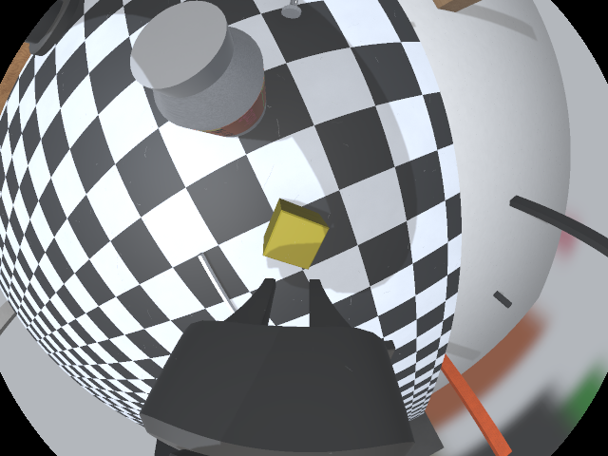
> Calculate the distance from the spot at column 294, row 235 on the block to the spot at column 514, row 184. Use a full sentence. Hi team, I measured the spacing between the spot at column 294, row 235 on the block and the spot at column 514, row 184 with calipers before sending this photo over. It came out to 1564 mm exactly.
Taking depth into account, the spot at column 294, row 235 on the block and the spot at column 514, row 184 are 1564 mm apart.
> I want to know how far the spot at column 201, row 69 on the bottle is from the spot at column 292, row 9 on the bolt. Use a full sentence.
A string stretched from the spot at column 201, row 69 on the bottle to the spot at column 292, row 9 on the bolt would measure 101 mm.
